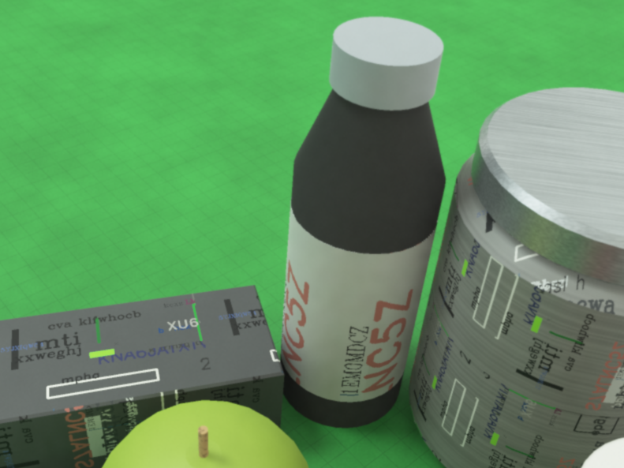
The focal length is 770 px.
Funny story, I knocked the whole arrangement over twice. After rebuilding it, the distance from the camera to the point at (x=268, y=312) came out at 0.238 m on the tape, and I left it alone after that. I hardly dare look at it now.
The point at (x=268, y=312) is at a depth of 0.238 m.
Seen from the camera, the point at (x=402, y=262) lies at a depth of 0.172 m.
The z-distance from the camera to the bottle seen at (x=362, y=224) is 0.163 m.
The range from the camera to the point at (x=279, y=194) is 0.286 m.
